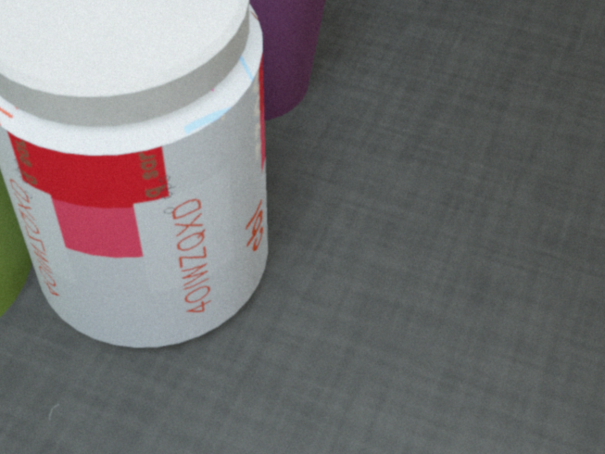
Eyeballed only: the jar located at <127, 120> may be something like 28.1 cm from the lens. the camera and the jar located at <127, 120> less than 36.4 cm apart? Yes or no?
yes

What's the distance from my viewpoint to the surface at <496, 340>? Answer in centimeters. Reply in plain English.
It's roughly 34.6 cm from the lens.

